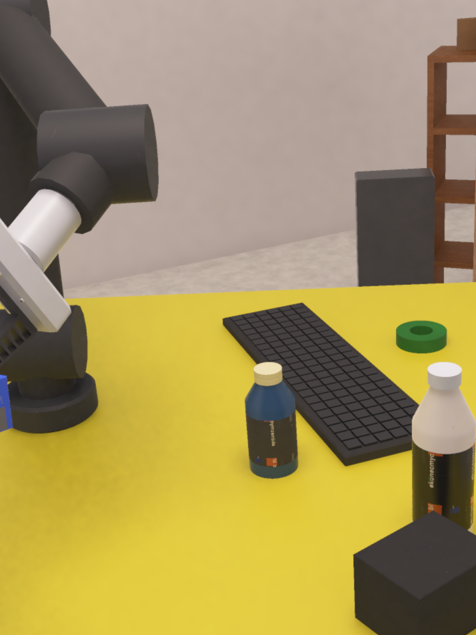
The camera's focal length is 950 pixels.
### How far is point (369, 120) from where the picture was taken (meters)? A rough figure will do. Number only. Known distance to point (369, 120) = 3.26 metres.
3.26

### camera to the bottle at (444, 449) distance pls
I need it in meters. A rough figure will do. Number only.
0.65

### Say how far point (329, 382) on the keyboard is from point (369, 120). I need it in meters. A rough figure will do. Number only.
2.49

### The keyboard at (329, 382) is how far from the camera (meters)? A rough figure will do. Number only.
0.91

